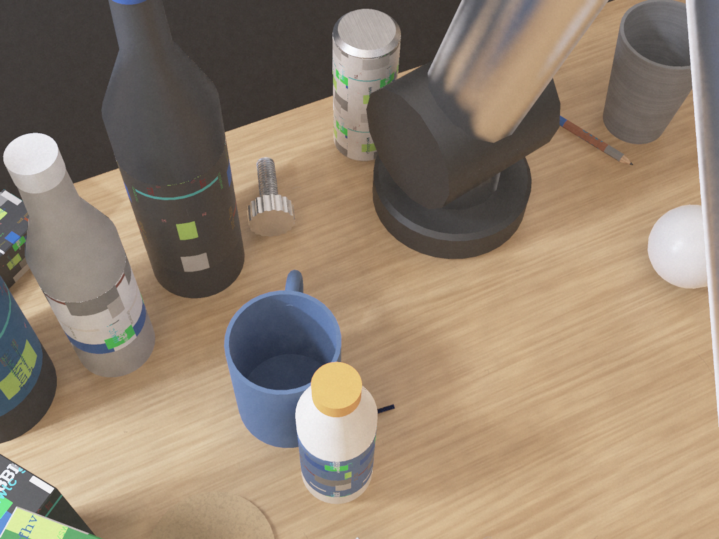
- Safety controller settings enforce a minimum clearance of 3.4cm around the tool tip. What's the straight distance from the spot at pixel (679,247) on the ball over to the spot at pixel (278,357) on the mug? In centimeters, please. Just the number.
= 31.9
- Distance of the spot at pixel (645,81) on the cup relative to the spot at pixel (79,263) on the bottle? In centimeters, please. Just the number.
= 47.2
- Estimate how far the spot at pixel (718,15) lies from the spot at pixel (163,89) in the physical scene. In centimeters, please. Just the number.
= 34.9
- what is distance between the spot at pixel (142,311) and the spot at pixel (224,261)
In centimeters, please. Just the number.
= 7.6
